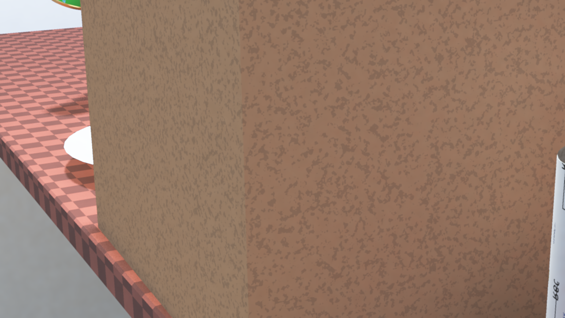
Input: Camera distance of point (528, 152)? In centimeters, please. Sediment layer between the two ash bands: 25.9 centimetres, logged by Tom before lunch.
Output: 50.4 centimetres
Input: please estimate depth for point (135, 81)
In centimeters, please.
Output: 57.7 centimetres
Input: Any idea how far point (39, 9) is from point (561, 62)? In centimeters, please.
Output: 138.5 centimetres
